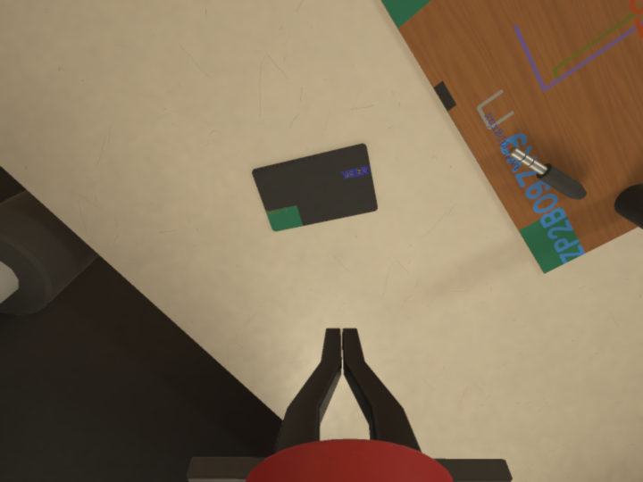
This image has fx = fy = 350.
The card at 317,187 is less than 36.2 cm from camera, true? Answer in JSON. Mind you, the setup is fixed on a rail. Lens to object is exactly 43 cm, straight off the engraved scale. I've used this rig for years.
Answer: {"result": false}
